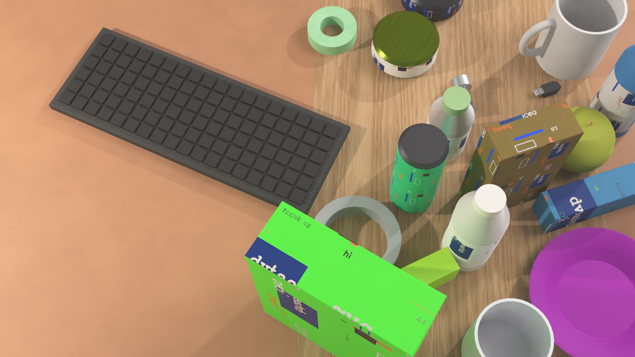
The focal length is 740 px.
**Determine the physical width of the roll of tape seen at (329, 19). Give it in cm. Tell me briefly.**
I'd say 6.3 cm.

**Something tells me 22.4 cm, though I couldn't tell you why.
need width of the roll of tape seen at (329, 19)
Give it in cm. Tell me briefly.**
6.3 cm or so.

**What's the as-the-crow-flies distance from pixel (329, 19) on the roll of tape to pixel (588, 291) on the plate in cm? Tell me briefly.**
~46.6 cm

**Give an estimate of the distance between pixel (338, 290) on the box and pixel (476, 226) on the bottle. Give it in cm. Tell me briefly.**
They're about 18.5 cm apart.

